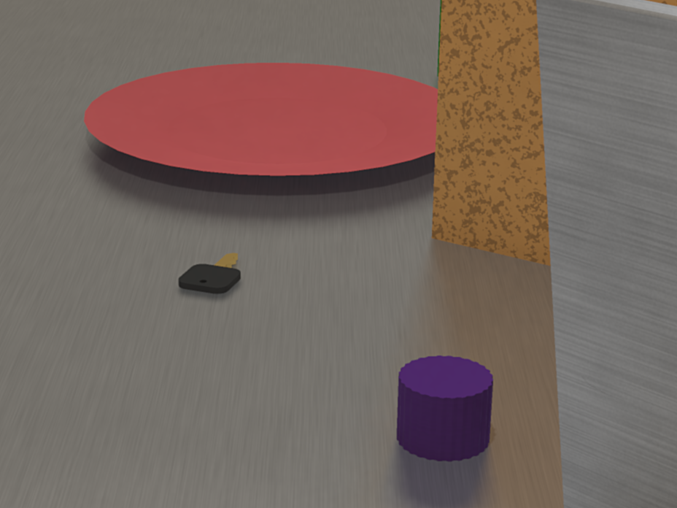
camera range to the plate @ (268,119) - 1058 mm.
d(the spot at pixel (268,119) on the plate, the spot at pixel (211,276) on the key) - 281 mm.
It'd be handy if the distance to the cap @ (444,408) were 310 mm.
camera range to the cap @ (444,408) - 620 mm.
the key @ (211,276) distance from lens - 799 mm.
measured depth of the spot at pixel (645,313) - 481 mm.
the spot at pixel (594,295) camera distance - 493 mm.
